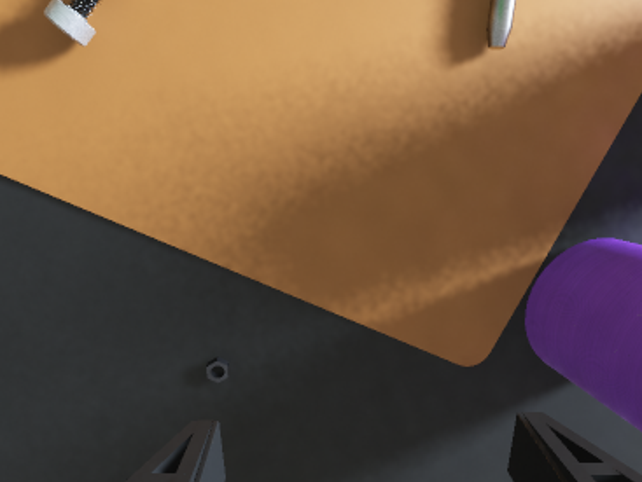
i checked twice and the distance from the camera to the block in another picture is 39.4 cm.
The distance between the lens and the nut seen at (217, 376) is 20.8 cm.
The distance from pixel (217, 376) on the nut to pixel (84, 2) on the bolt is 15.3 cm.
